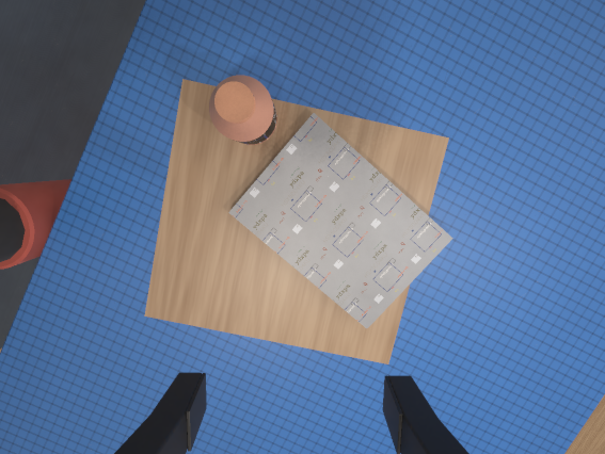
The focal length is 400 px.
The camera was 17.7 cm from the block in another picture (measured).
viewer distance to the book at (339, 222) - 42.3 cm.
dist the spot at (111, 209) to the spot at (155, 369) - 19.3 cm.
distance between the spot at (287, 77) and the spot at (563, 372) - 46.5 cm.
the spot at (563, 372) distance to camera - 47.7 cm.
